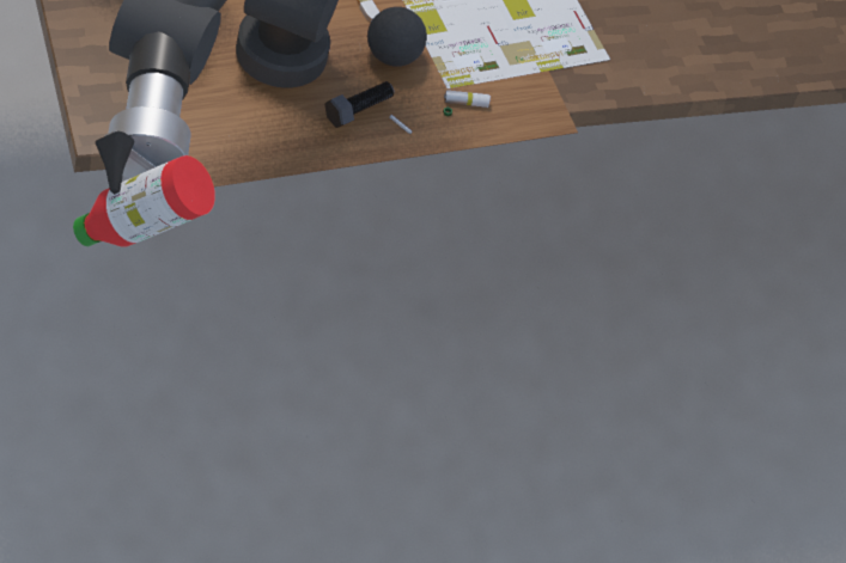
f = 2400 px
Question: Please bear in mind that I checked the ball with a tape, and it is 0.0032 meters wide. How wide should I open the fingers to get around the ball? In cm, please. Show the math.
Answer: 0.0032 meters can't be right, so I'll go by the picture.
Depth ≈ 269.8 cm
Opposite edges: (367, 36), (426, 36)
Span in the image = 426 - 367 = 59 px
True span = depth * span in the image / focal length = 269.8 * 59 / 2400 = 6.6 cm
